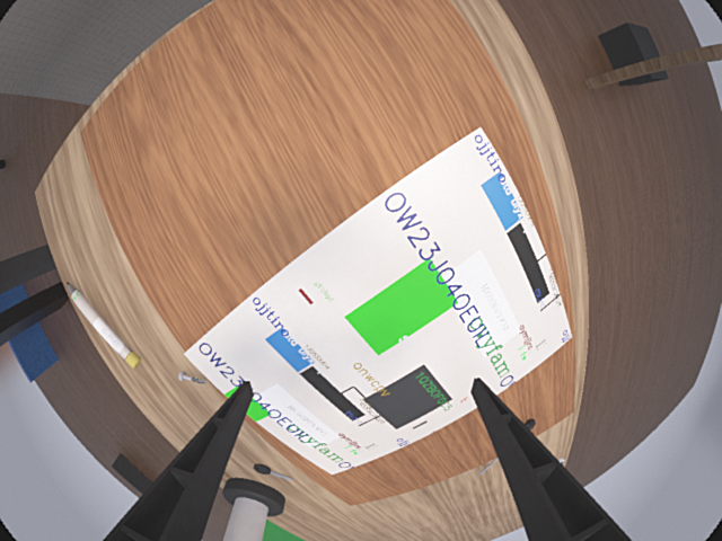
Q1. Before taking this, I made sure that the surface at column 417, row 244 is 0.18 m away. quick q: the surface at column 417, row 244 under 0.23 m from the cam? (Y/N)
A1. Y

